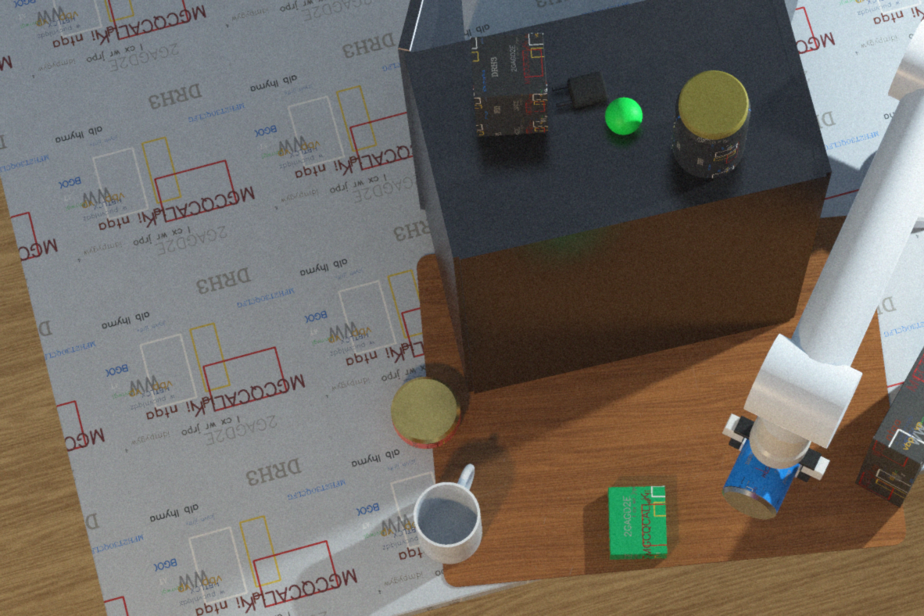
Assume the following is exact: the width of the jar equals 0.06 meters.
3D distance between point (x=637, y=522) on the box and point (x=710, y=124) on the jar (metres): 0.57
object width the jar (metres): 0.06
